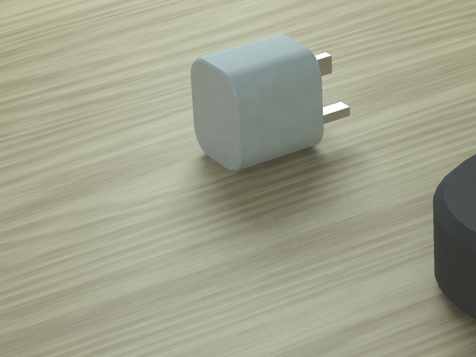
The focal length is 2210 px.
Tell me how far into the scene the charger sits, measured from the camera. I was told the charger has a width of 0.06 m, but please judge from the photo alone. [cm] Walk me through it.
True size ~ 5.6 cm
Edges: (194, 122), (321, 80)
Apparent size = sqrt((321 - 194)**2 + (122 - 80)**2) = 134 px
Distance from the camera = focal length * true size / apparent size = 2210 * 5.6 / 134 = 92.4 cm
